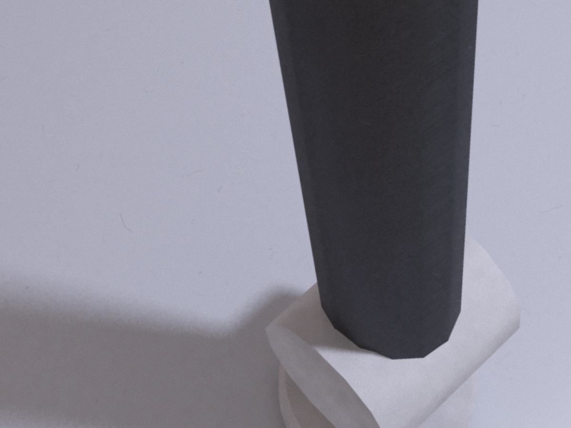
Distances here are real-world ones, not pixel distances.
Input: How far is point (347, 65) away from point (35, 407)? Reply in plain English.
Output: It comes to 0.424 meters.
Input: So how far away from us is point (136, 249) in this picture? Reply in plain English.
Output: 0.757 meters.
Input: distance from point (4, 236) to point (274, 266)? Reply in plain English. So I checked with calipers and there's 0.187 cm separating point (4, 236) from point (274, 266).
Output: It looks closer to 0.187 meters, so I'd double-check that 0.187 cm.
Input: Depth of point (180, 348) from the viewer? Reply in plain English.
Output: I'd estimate 0.727 meters.
